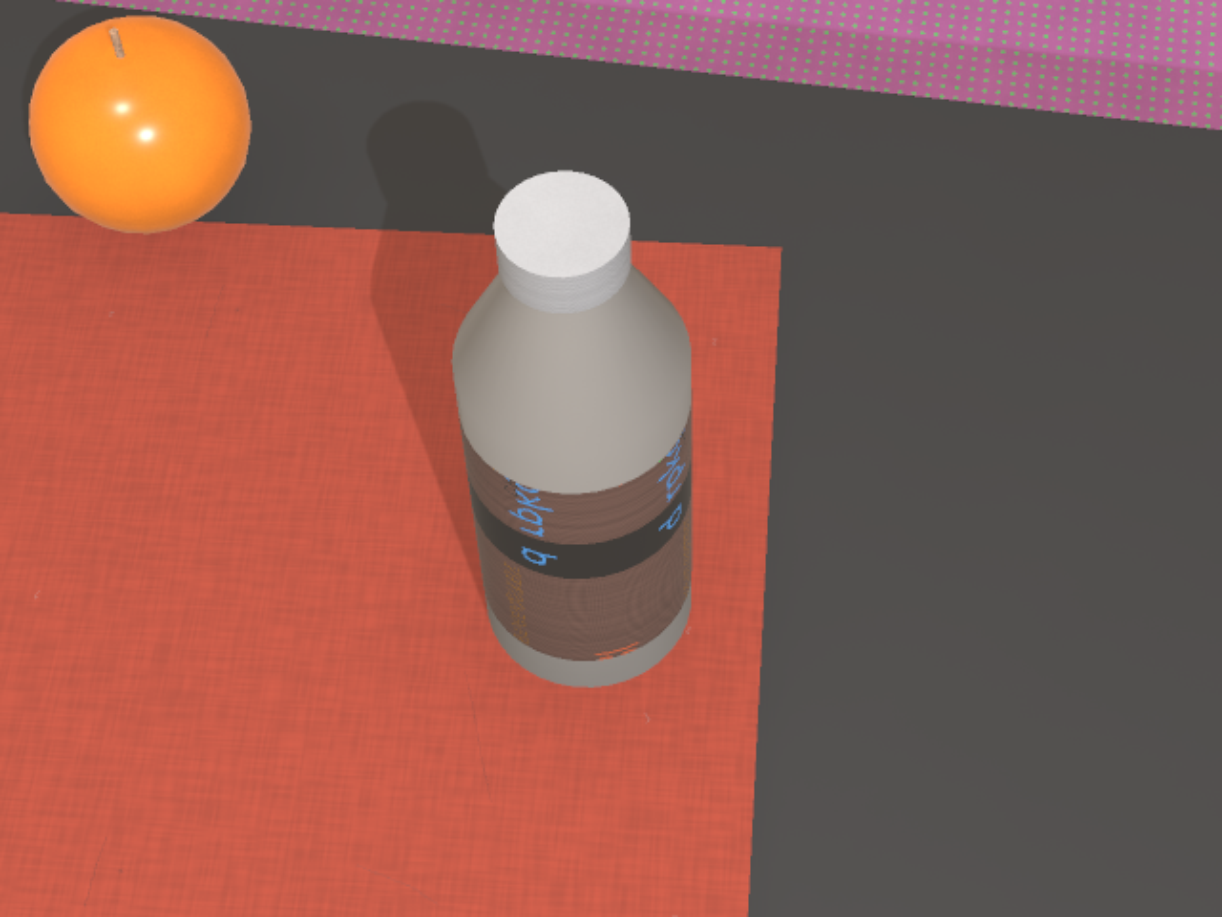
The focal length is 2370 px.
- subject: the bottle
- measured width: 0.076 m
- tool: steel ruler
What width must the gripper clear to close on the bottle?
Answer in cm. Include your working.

Physical span ≈ 7.6 cm (your figure)
Answer: 7.6 cm
